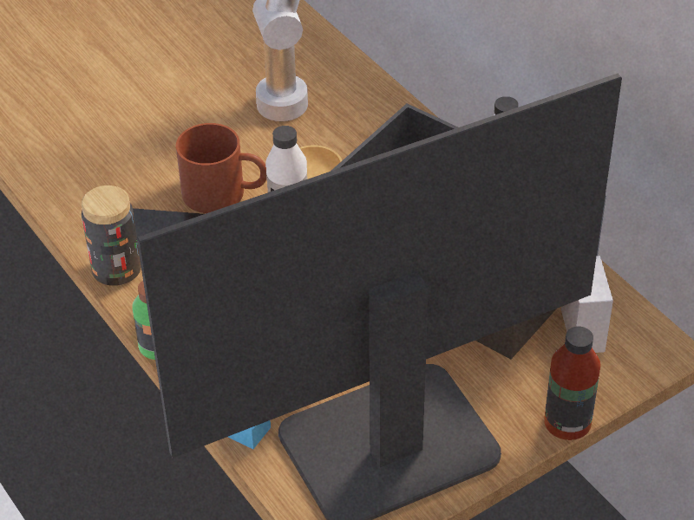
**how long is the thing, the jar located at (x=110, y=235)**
approximately 0.13 metres

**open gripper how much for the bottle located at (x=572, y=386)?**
approximately 0.05 metres

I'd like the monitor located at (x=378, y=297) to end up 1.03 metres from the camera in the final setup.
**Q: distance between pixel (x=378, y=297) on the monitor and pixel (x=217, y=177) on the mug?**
approximately 0.51 metres

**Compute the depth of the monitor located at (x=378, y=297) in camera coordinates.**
approximately 1.57 metres

